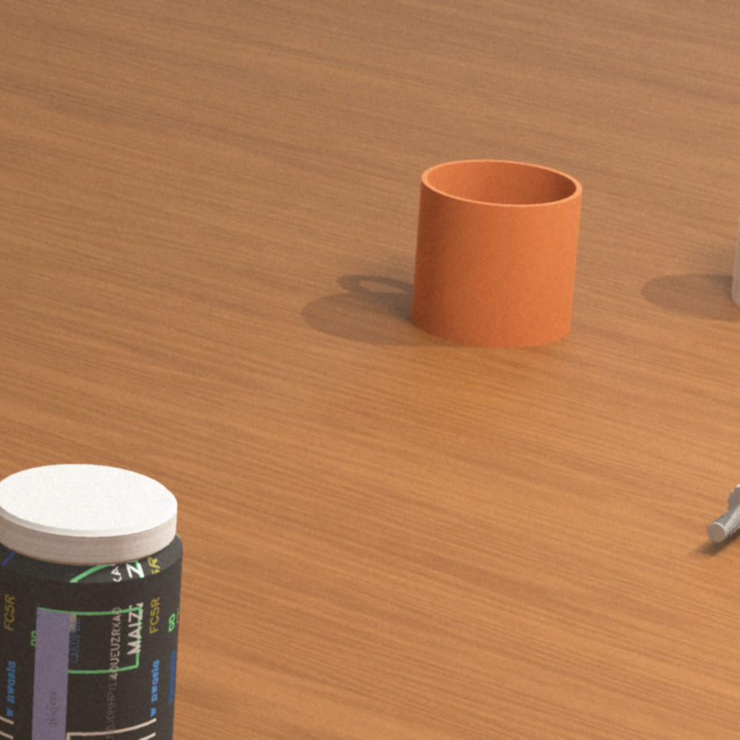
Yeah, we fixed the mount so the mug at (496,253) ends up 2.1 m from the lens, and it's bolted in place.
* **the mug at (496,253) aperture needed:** 0.1 m
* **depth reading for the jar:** 1.5 m
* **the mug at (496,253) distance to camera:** 2.1 m
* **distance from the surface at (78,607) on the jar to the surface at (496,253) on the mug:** 0.6 m
